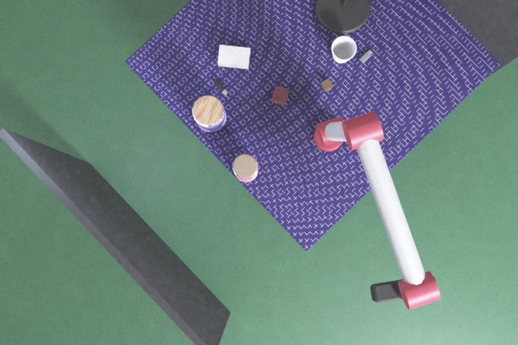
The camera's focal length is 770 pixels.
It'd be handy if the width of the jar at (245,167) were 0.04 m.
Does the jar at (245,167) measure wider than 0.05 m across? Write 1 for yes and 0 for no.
1
